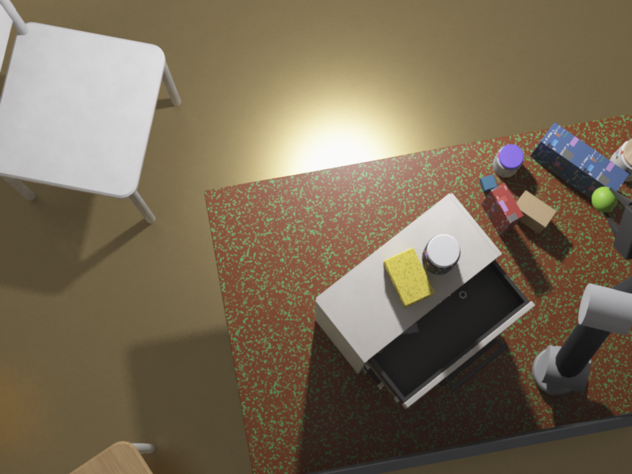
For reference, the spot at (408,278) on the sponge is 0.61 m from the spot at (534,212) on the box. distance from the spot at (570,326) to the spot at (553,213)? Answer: 0.33 m
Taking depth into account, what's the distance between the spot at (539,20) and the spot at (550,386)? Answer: 1.55 m
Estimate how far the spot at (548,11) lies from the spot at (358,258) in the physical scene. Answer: 1.43 m
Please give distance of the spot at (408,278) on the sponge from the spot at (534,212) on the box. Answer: 0.61 m
